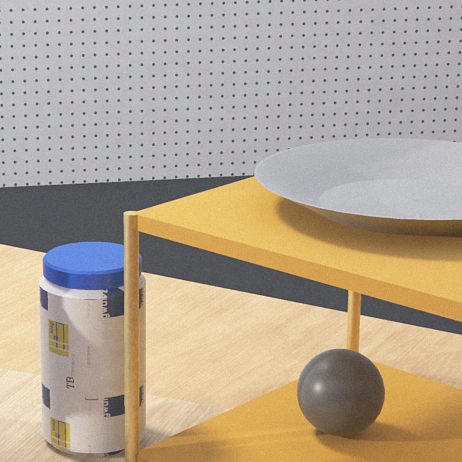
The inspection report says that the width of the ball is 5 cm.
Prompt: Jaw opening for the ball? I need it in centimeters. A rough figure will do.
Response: 5 cm

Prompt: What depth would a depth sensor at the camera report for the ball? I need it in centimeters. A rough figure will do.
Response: ~86 cm

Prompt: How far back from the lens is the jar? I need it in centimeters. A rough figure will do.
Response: ~86 cm

